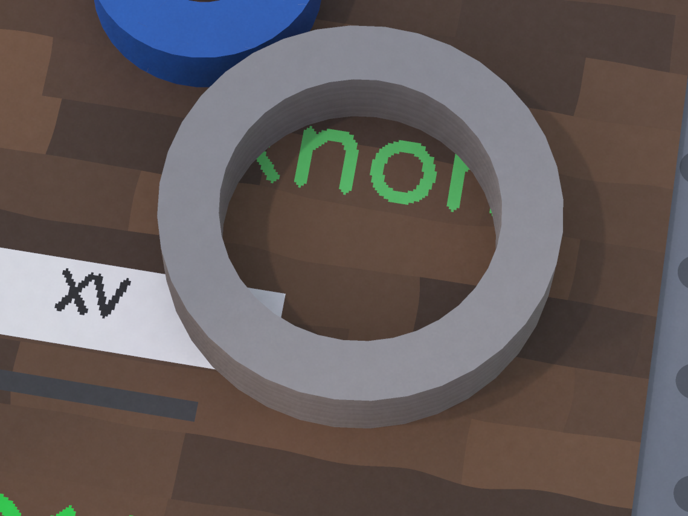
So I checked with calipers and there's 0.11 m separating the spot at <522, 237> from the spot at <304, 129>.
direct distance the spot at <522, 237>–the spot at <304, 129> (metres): 0.11
